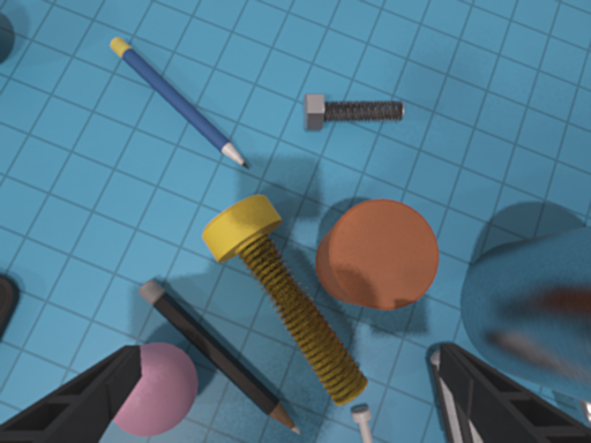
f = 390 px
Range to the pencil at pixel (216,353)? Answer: Looks like 195 millimetres.
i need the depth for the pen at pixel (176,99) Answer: Close to 218 millimetres.
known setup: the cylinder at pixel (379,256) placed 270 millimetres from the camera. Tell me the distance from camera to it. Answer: Based on your figure, 270 millimetres.
